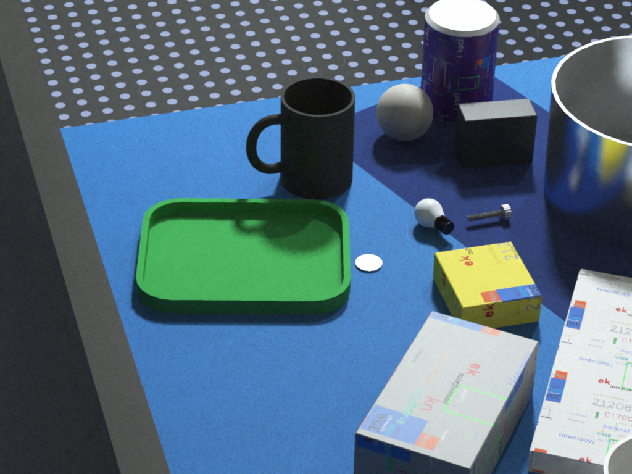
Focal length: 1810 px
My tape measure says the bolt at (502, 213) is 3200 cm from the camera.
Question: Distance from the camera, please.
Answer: About 170.2 cm, going by the photo. Is 3200 cm a typo?

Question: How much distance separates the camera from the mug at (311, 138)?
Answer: 168.8 cm.

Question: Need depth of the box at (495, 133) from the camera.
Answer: 175.5 cm.

